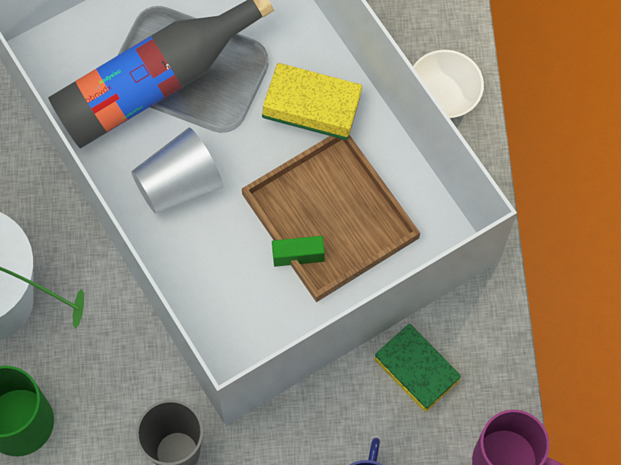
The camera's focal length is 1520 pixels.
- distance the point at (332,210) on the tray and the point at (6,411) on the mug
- 0.47 m
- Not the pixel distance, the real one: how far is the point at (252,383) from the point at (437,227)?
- 0.34 m
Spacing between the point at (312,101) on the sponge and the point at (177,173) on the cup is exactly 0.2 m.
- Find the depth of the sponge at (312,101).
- 1.92 m
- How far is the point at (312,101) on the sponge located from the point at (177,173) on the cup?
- 0.2 m
